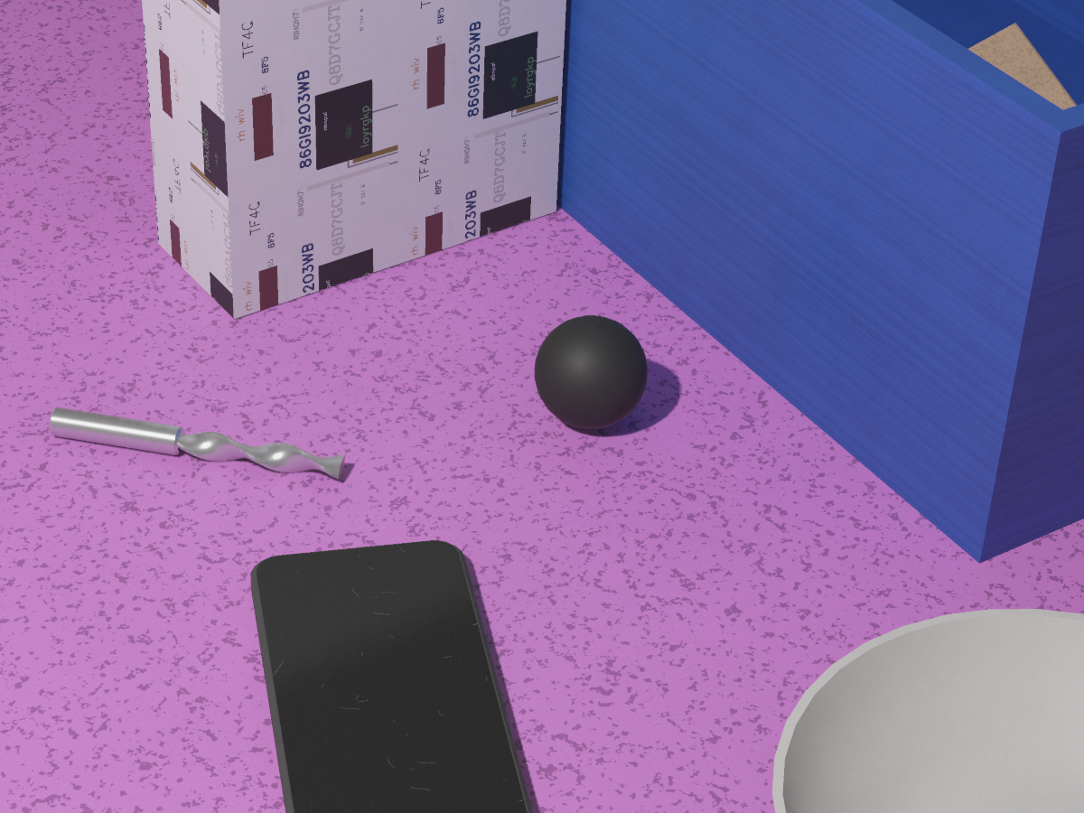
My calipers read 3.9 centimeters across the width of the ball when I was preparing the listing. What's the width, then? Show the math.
Physical size ≈ 3.9 cm (from the question)
No estimate is needed, so the answer is 3.9 cm.
